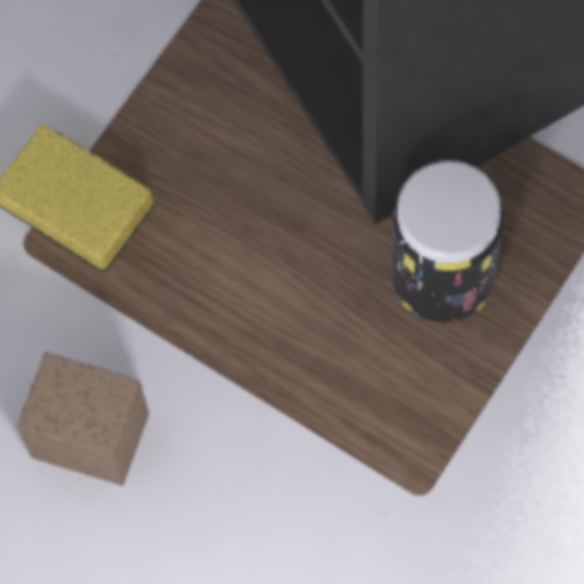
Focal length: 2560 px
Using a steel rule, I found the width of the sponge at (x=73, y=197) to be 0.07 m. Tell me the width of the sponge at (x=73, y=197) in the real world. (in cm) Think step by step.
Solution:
Actual size = 7.0 cm (your figure)
So the width is 7.0 cm.
